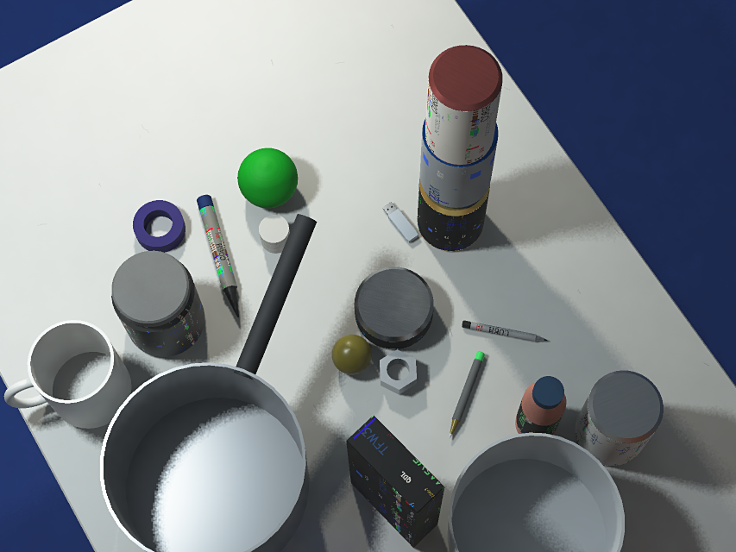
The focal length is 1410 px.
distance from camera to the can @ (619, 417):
1.38 m
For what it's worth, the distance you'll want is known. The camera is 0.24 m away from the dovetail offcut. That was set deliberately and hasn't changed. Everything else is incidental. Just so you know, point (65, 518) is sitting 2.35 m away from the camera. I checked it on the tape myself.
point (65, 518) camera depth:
2.35 m
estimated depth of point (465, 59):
1.26 m
